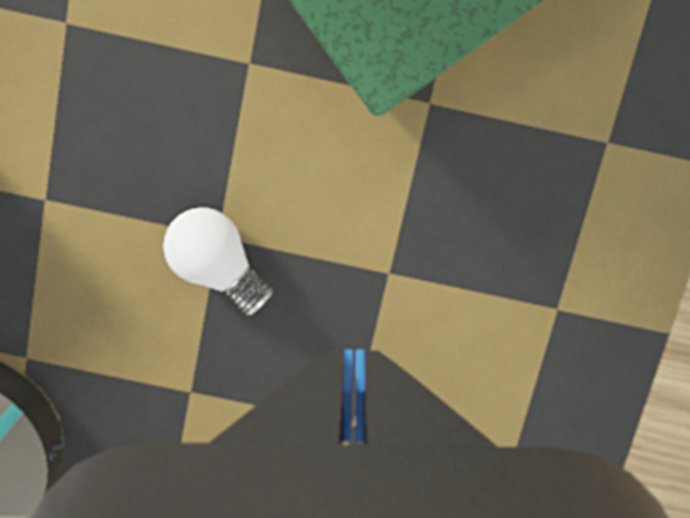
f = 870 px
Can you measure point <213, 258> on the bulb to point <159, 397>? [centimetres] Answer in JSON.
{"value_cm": 7}
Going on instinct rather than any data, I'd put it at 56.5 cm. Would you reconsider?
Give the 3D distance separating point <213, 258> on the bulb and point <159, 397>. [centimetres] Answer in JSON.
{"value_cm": 7}
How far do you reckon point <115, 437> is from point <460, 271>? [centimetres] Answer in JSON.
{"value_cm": 13.9}
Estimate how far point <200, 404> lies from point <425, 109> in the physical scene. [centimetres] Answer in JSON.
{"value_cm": 13.2}
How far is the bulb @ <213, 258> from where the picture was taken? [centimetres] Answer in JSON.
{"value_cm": 27.3}
